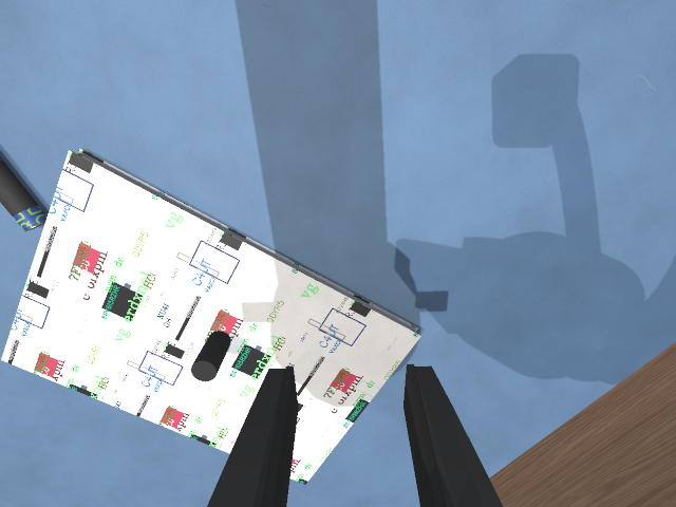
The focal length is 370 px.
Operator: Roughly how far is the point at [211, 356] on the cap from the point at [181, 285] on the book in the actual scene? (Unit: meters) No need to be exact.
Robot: 0.05 m
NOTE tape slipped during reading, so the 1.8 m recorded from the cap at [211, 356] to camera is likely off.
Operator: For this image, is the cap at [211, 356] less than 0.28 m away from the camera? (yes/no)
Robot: yes
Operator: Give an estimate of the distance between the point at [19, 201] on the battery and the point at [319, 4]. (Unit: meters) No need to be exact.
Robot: 0.2 m
